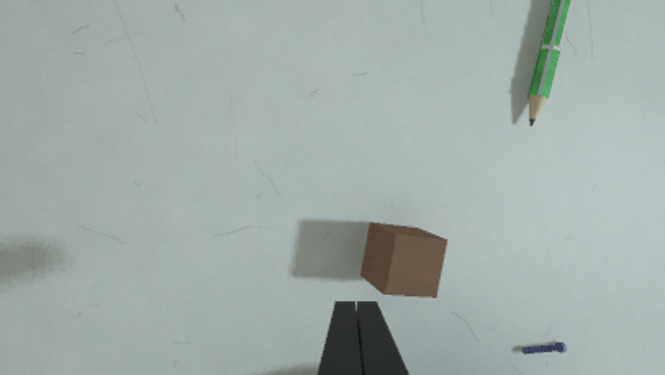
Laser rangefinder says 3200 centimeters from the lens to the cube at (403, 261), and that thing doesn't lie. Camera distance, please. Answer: I think there's been a mix-up: it looks like 18.5 centimeters, not 3200 centimeters.
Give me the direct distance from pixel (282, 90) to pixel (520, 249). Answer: 16.6 centimeters.
